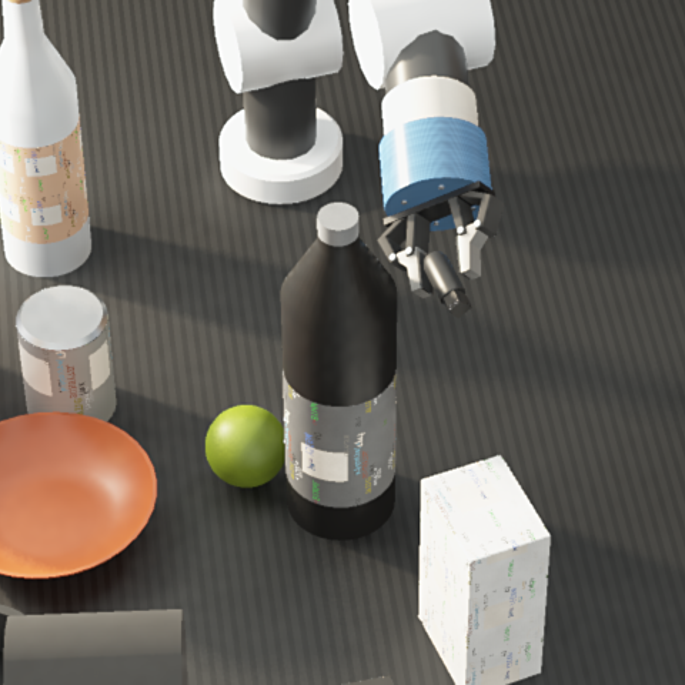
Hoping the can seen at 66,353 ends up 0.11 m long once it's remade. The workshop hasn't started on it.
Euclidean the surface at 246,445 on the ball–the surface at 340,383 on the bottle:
0.15 m
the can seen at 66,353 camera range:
2.21 m
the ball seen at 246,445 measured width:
0.06 m
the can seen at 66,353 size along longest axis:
0.1 m
